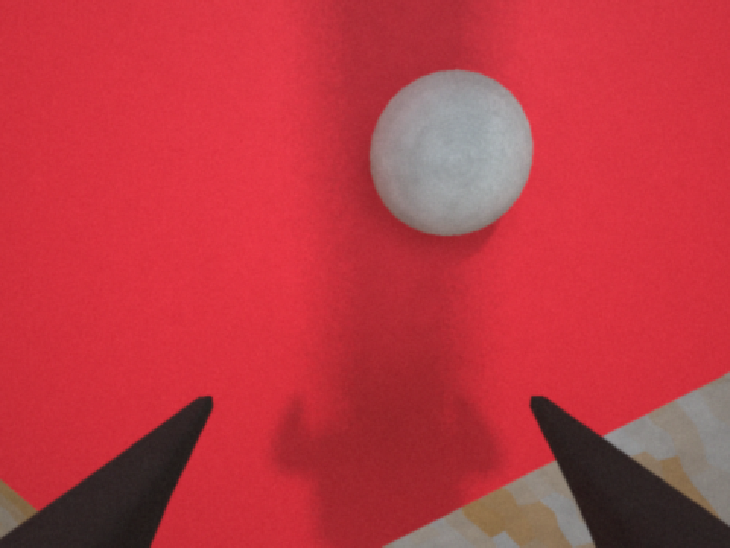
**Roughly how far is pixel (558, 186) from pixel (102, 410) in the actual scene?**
About 32.5 cm, straight-line.

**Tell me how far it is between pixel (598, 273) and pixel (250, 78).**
Roughly 21.4 cm.

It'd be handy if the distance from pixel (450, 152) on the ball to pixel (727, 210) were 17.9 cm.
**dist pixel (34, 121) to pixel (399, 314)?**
That's roughly 23.2 cm.

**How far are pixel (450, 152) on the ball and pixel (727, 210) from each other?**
I'd say 16.9 cm.

